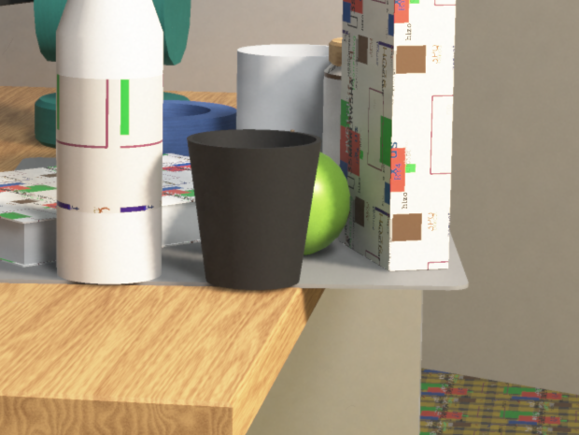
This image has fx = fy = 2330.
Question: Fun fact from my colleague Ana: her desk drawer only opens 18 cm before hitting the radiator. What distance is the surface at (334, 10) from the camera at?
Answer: 215.3 cm

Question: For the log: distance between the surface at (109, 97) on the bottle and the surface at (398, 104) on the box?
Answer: 16.8 cm

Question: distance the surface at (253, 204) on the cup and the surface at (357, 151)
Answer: 13.7 cm

